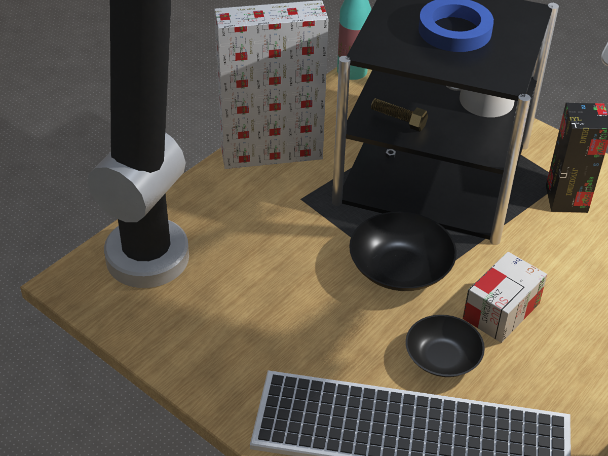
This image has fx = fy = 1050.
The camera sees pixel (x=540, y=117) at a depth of 10ft.
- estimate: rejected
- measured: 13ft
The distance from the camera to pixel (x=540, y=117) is 13ft.
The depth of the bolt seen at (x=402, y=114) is 7ft.
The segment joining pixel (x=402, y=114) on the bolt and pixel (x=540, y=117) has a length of 7ft.
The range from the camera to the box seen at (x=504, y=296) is 6ft.
